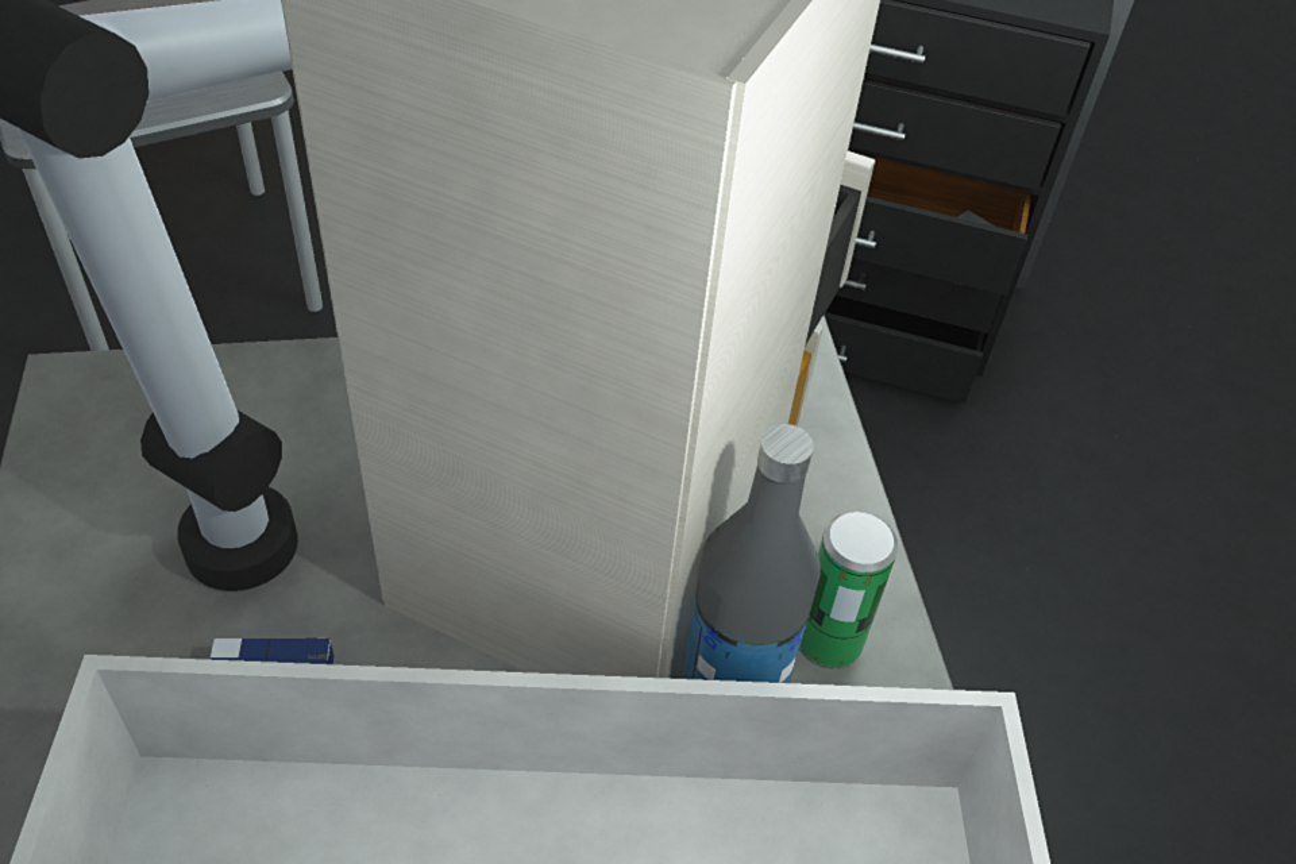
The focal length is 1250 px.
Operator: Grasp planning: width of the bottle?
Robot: That'd be about 7.3 centimetres.
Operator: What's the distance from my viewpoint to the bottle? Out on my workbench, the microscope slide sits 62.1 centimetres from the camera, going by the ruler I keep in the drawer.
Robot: I'd estimate 75.9 centimetres.
